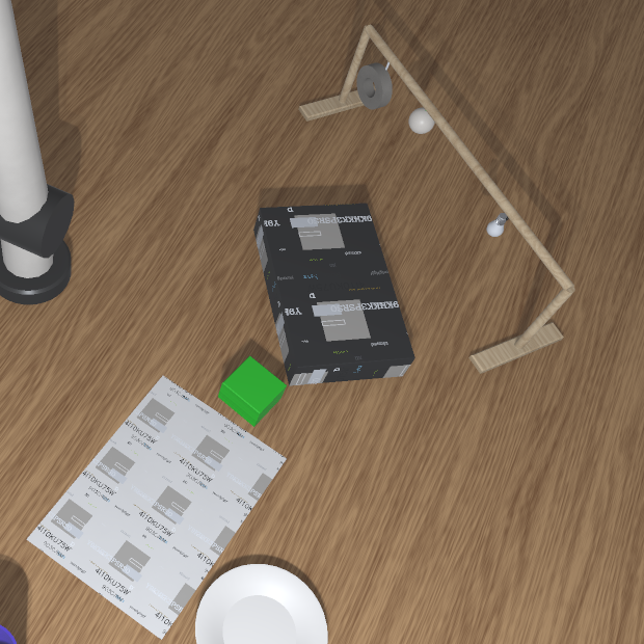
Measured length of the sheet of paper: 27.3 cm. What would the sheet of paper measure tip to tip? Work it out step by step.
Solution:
True size = 27.3 cm (as stated)
There's nothing to calculate: the length is 27.3 cm.
